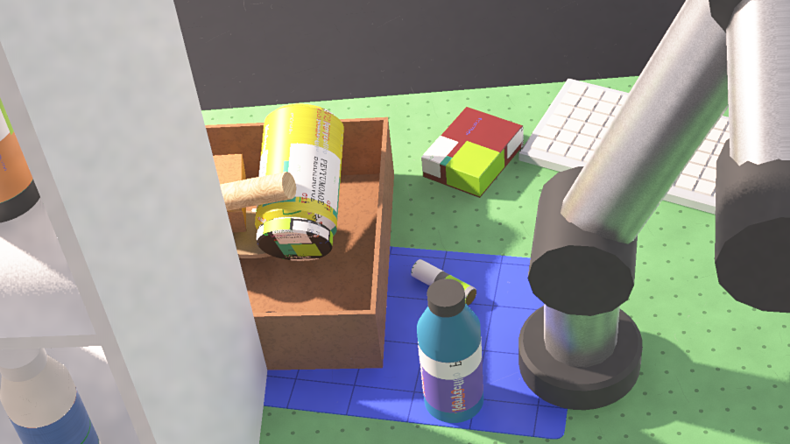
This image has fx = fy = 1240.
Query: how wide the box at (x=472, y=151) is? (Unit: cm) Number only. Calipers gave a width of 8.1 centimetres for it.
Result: 8.1
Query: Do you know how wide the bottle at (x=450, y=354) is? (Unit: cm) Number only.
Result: 5.6
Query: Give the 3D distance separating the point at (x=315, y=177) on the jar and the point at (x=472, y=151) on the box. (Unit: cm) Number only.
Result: 22.5
